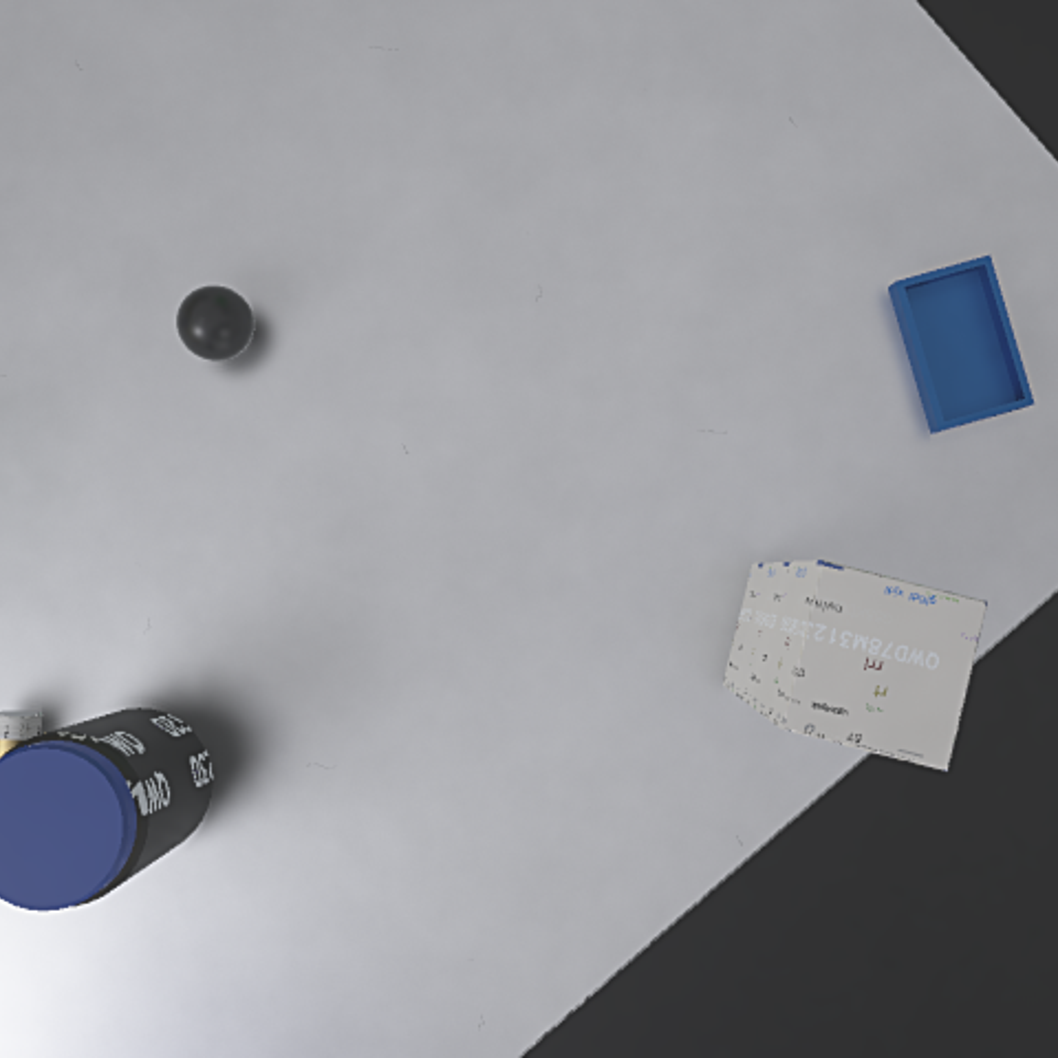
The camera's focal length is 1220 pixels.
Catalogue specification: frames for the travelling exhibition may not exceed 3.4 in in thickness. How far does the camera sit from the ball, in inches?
roughly 26.6 in
